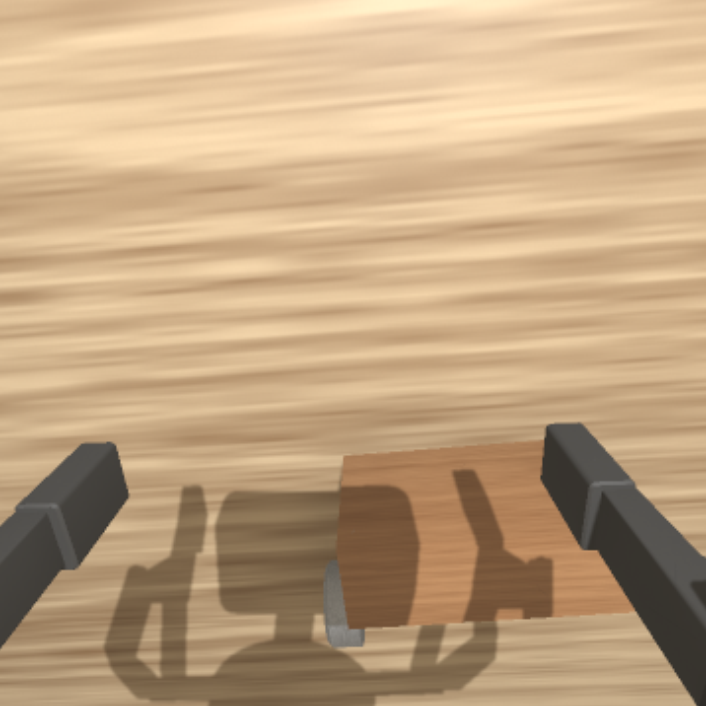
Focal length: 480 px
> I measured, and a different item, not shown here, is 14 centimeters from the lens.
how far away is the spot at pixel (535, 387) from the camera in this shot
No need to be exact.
21 centimeters.
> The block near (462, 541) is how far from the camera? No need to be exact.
16 centimeters.
